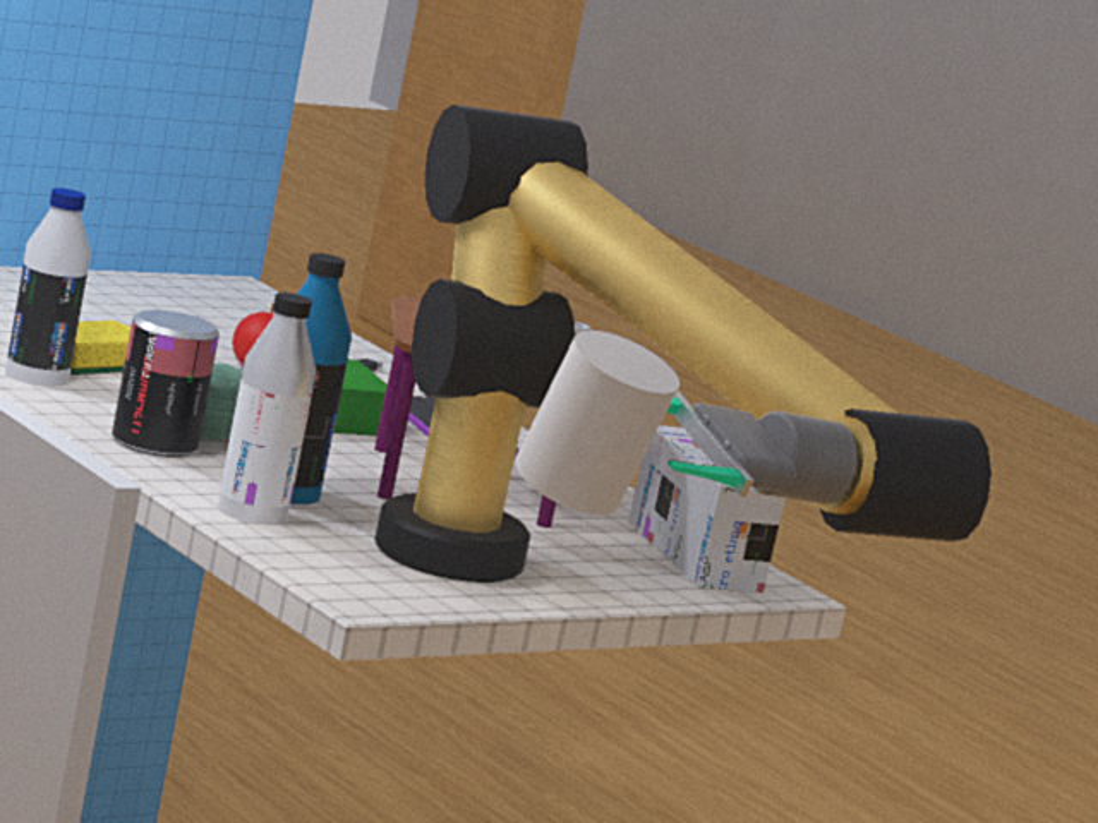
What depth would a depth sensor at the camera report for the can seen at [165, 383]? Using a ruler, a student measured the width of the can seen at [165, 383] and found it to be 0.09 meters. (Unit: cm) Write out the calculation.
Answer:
Actual size = 9.0 cm (given)
Edges: (123, 376), (207, 391)
Apparent size = sqrt((207 - 123)^2 + (391 - 376)^2) = 85 px
Focal length: about 3470 px
Distance from the camera = focal length * actual size / apparent size = 3470 * 9.0 / 85 = 367.4 cm
